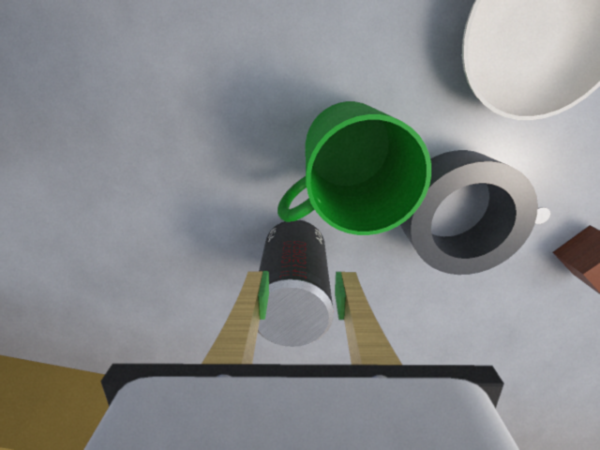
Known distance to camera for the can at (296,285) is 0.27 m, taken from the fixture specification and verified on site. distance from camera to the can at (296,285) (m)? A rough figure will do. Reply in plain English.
0.27 m from the camera.

